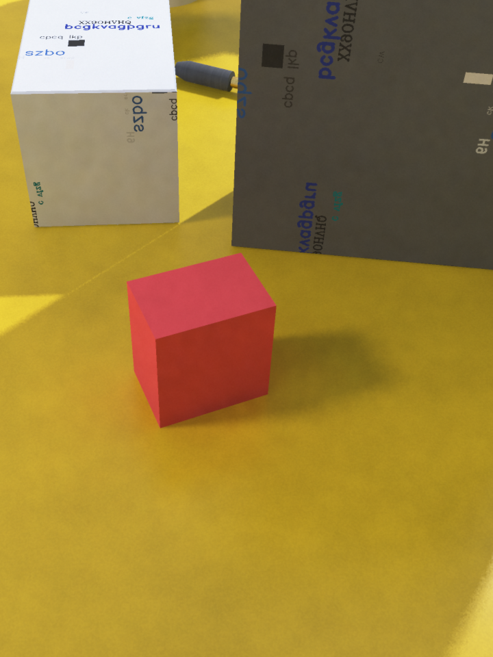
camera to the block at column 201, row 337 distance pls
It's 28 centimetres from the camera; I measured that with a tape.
28 centimetres
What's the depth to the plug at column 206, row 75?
around 48.3 centimetres
